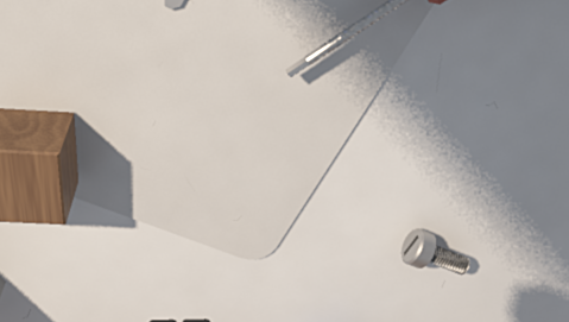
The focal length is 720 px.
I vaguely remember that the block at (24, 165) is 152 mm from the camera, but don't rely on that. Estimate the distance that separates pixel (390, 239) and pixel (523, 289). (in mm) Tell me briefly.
My estimate is 85 mm.
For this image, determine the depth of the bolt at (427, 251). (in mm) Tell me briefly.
Approximately 357 mm.
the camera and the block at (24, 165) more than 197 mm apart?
Yes
